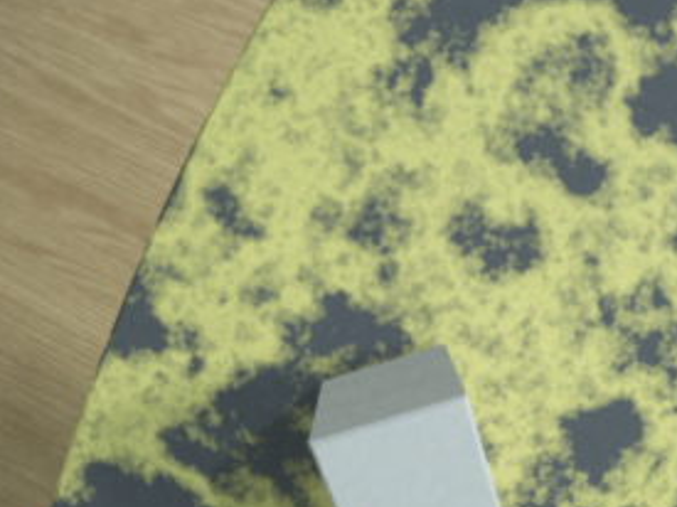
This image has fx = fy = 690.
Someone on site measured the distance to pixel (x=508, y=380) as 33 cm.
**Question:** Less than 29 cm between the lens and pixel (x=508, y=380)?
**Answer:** no

